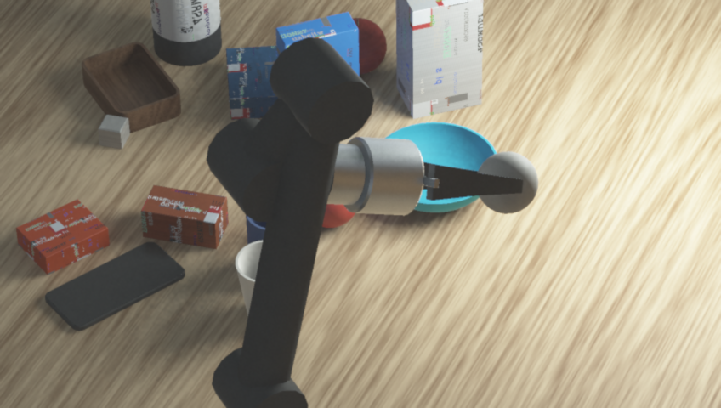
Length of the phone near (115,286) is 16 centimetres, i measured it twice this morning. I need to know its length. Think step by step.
Actual span ≈ 16.0 cm, as given
There's nothing to calculate: the length is 16.0 cm.
